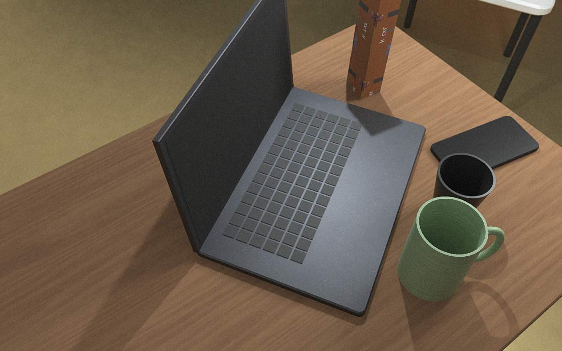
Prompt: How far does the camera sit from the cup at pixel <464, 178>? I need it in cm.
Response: 76.2 cm.

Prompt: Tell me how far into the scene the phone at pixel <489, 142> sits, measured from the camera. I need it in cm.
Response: 84.4 cm.

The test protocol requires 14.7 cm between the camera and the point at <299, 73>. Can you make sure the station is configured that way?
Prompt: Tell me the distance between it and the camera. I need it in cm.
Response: 93.9 cm.

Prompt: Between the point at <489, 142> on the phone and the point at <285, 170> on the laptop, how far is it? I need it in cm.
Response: 31.7 cm.

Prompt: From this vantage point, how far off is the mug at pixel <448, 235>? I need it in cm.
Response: 70.2 cm.

